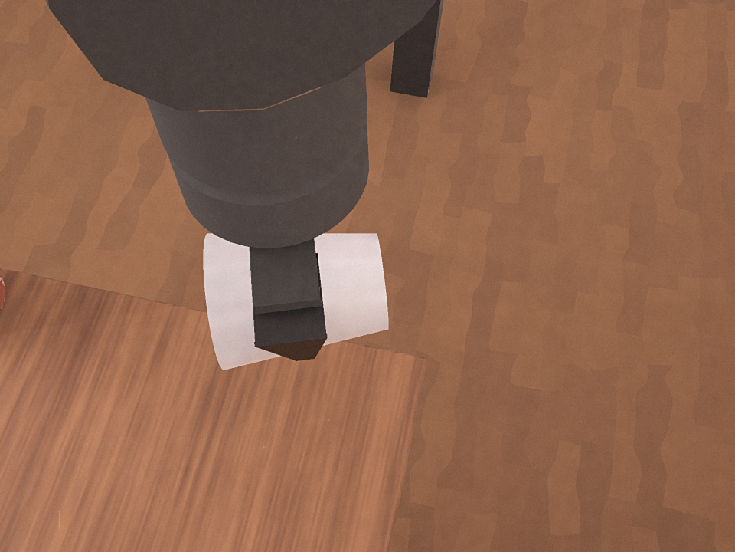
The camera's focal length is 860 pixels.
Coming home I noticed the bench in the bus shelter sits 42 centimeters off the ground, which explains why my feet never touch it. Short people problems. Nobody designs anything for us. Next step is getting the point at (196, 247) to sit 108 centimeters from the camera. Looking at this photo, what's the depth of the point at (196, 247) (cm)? 149
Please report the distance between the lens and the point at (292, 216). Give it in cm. 29
